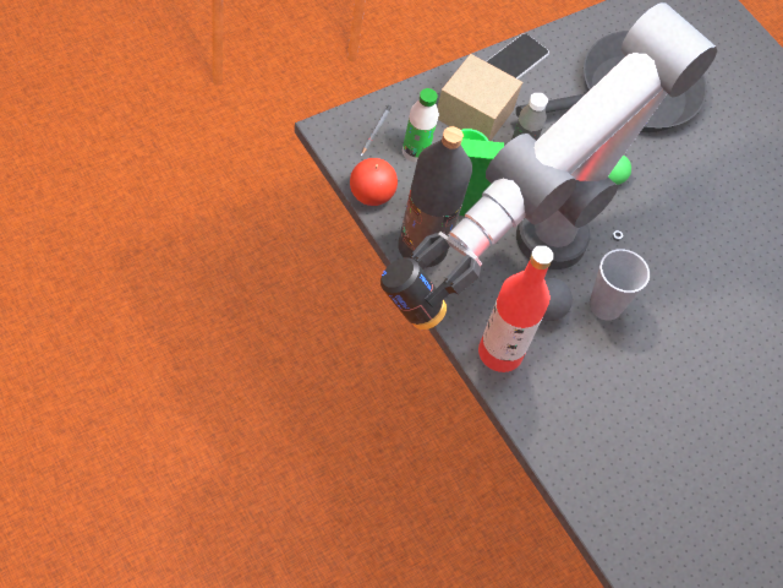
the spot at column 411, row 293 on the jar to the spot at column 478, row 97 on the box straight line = 0.53 meters
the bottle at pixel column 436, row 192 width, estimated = 0.08 meters
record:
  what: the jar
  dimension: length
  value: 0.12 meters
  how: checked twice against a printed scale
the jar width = 0.06 meters
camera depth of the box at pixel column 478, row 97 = 2.19 meters
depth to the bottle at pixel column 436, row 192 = 1.9 meters
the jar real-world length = 0.12 meters
